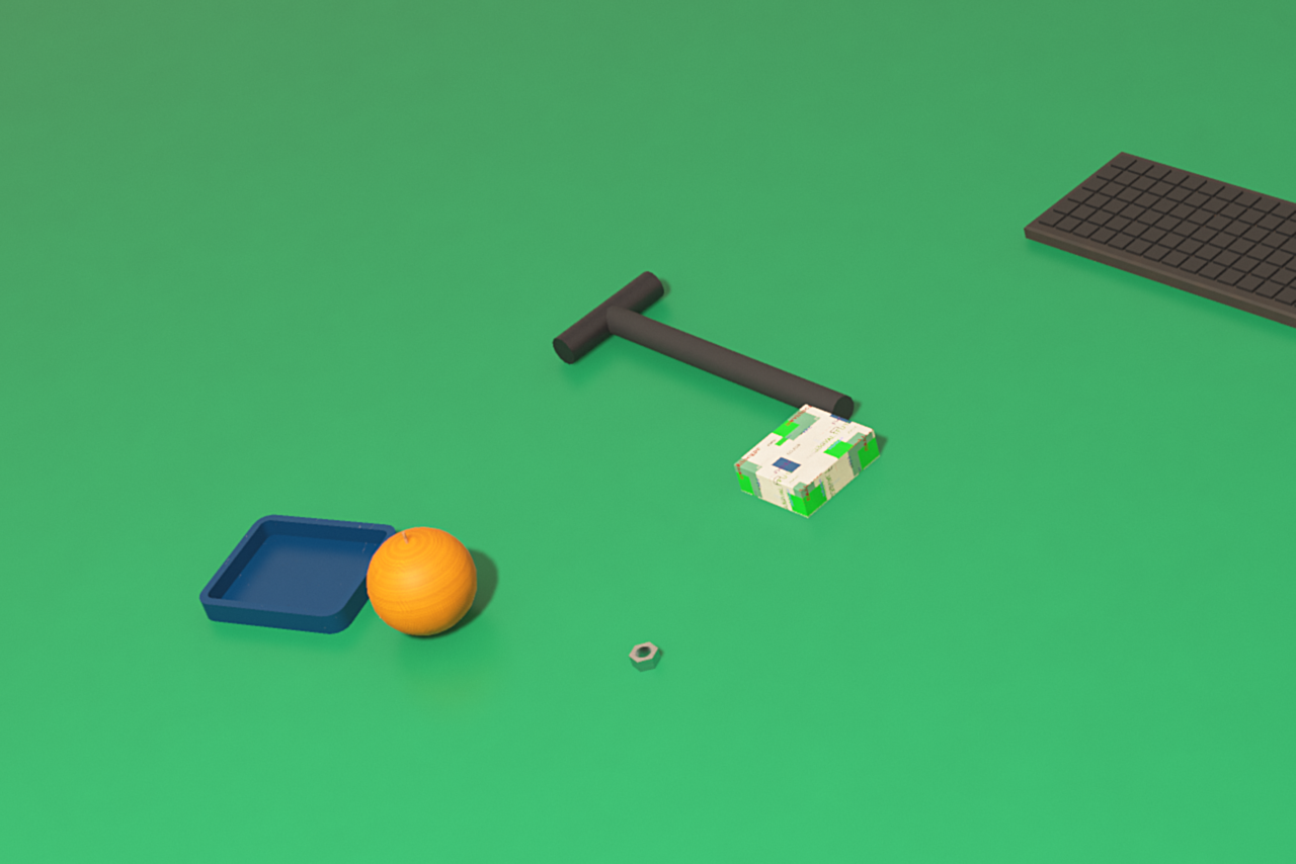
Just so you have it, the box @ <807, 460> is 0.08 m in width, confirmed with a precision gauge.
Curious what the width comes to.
0.08 m

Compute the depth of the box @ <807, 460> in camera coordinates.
1.89 m from the camera.

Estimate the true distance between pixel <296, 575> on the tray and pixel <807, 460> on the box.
Straight line: 0.37 m.

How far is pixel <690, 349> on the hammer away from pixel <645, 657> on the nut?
It comes to 0.32 m.

